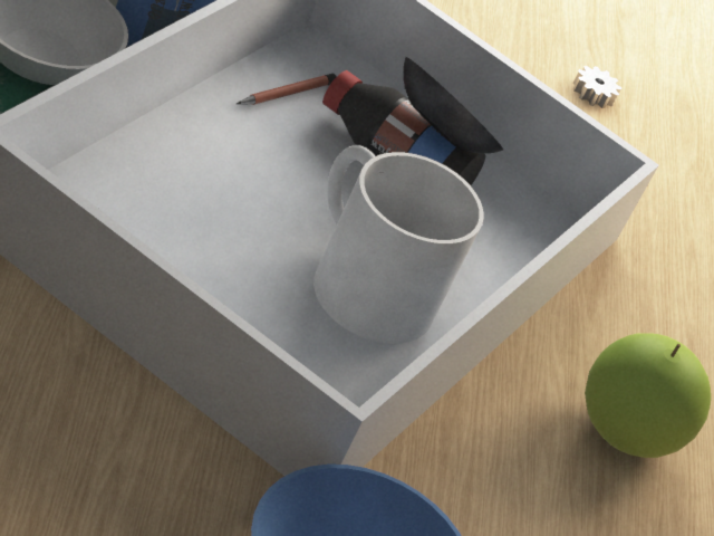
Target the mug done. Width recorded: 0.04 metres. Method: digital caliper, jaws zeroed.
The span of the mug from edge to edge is 0.04 metres.
